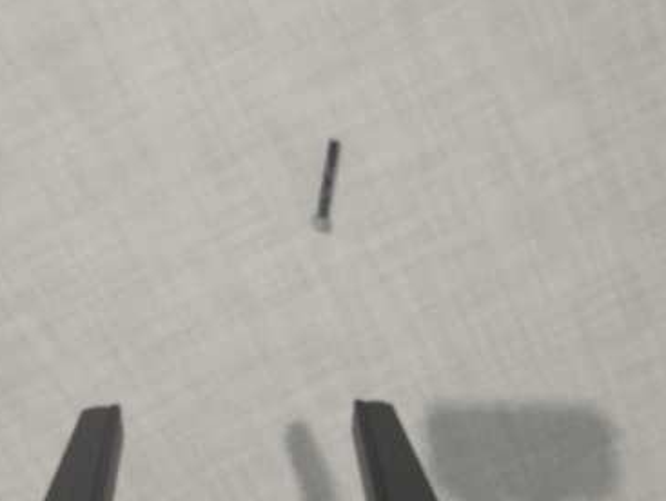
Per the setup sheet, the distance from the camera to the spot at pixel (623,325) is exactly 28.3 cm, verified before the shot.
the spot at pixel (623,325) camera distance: 28.3 cm.
